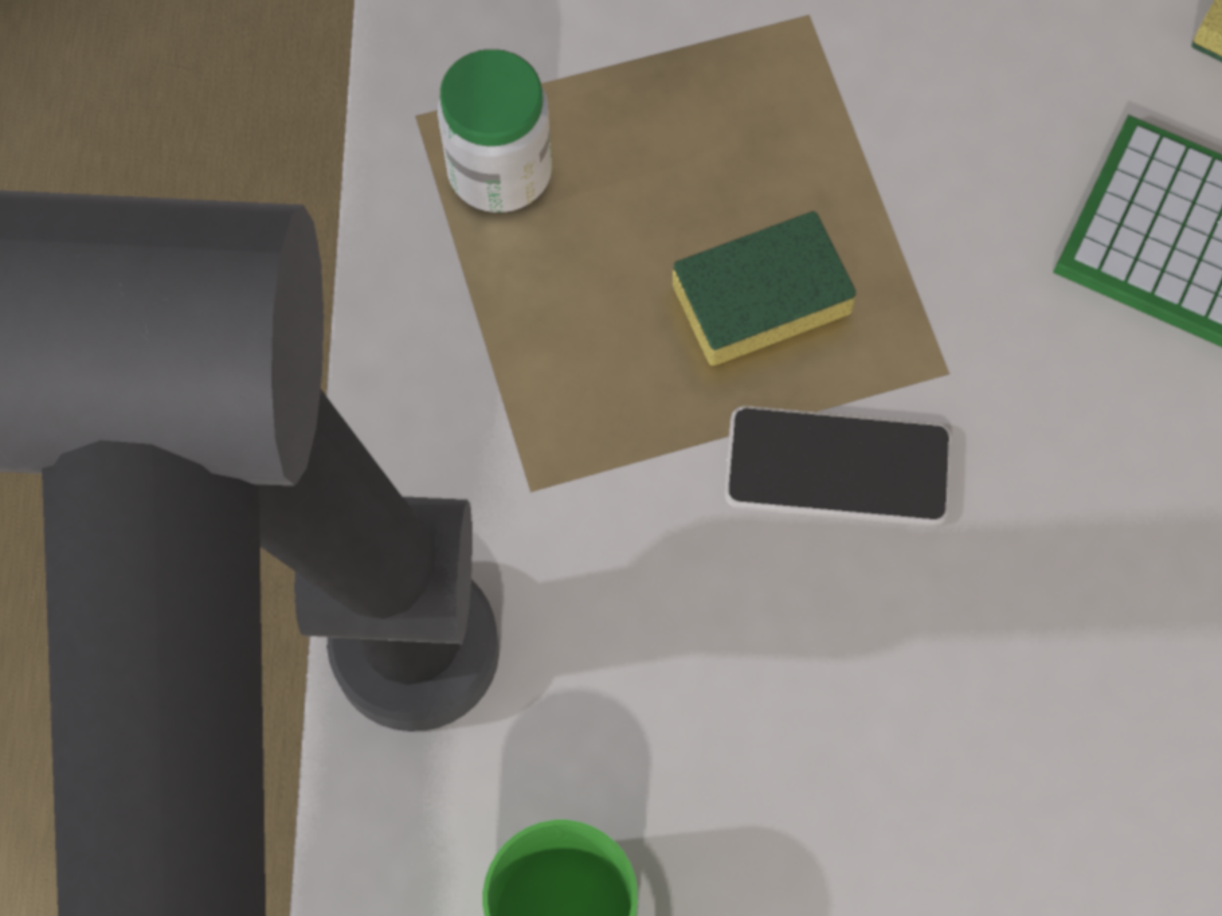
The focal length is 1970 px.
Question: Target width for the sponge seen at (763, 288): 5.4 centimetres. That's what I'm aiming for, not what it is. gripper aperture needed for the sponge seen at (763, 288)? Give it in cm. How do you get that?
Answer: Depth ≈ 128.1 cm
Edges: (744, 236), (783, 339)
Apparent size = √((783 - 744)² + (339 - 236)²) = 110 px
Physical size = depth × apparent size / focal length = 128.1 × 110 / 1970 = 7.2 cm
